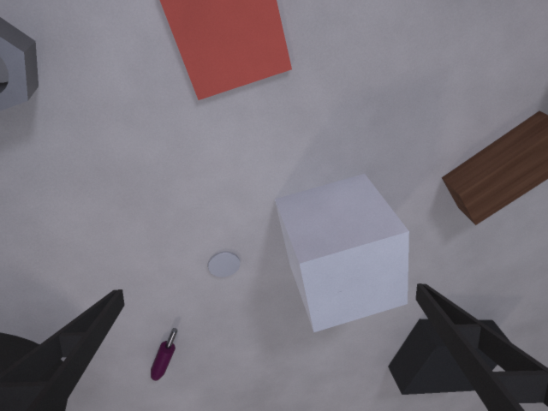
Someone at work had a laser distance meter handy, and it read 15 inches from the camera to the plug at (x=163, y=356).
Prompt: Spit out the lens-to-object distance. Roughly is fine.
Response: The distance between the lens and the plug at (x=163, y=356) is 15 inches.

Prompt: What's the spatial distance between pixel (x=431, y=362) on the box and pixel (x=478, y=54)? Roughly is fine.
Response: Between pixel (x=431, y=362) on the box and pixel (x=478, y=54), the distance is 13 inches.

